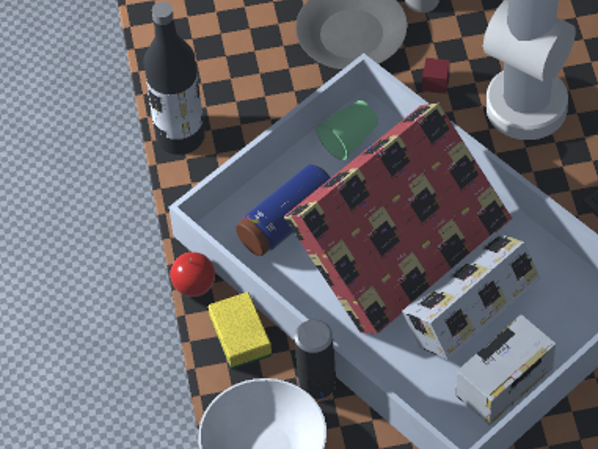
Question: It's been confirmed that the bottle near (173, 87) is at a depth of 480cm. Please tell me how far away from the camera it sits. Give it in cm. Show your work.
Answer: Distance from the camera ≈ 480.0 cm (given)
There's nothing to calculate: the depth is 480.0 cm.
